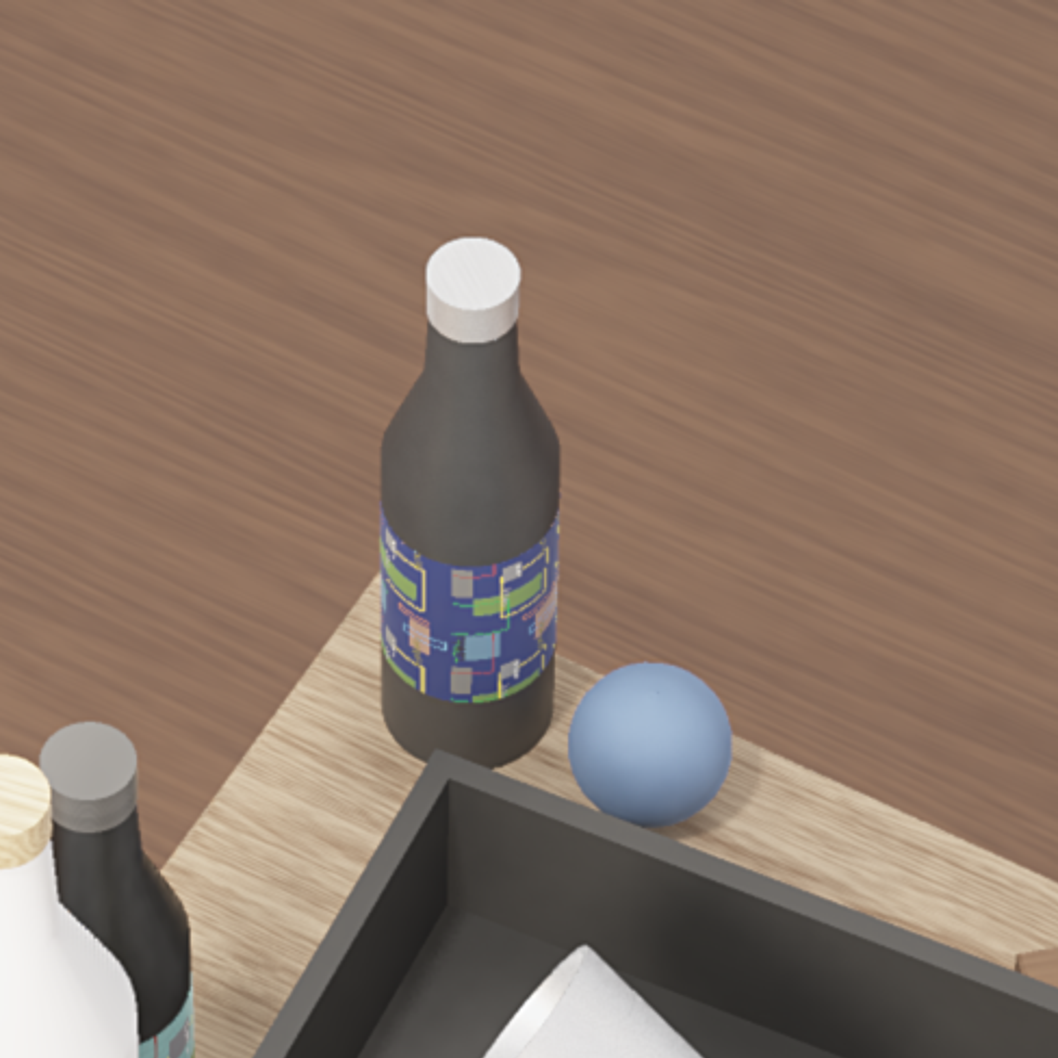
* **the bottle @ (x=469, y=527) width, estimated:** 0.06 meters
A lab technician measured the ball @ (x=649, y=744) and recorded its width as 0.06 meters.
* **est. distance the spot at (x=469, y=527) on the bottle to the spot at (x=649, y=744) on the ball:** 0.12 meters
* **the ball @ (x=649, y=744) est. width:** 0.06 meters
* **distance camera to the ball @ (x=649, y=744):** 3.14 meters
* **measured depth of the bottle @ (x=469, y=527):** 3.08 meters
